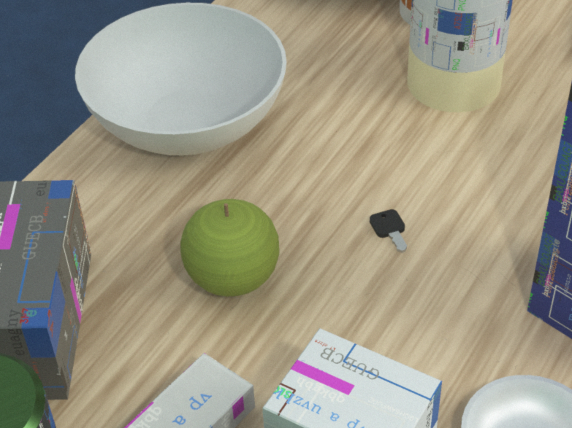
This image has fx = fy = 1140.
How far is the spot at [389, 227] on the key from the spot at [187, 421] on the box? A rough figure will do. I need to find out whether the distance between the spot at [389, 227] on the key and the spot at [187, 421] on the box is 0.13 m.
About 0.22 m.
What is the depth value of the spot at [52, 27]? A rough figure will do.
About 2.16 m.
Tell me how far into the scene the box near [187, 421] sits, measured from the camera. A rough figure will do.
About 0.67 m.
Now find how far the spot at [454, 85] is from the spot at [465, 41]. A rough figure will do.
About 0.04 m.
